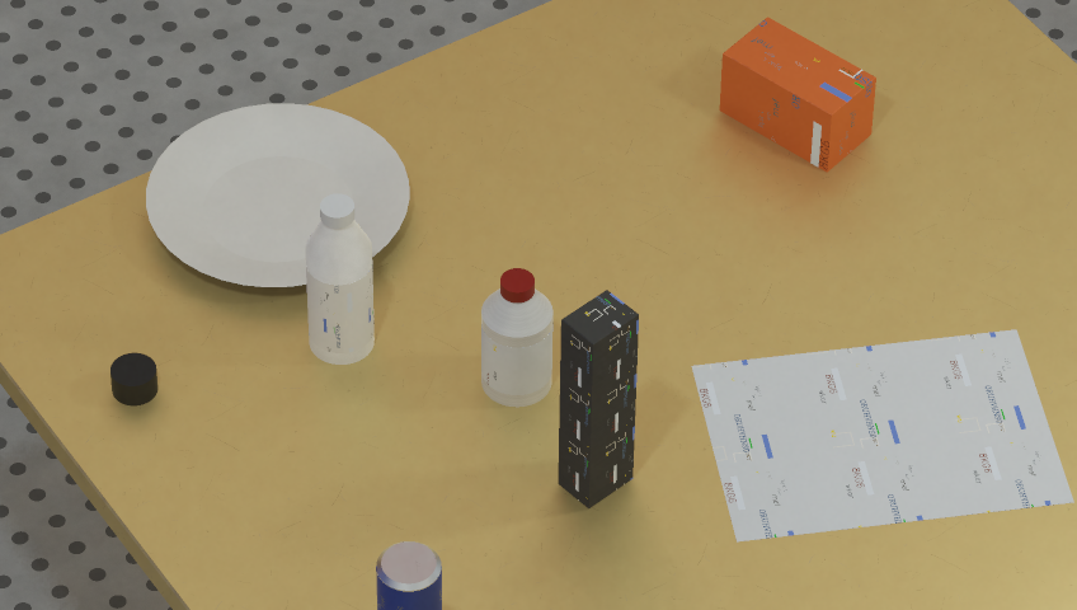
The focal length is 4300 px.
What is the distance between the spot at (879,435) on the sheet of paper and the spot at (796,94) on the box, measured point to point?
1.2 feet
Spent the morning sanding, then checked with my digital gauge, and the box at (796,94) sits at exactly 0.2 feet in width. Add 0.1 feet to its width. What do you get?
0.3 feet
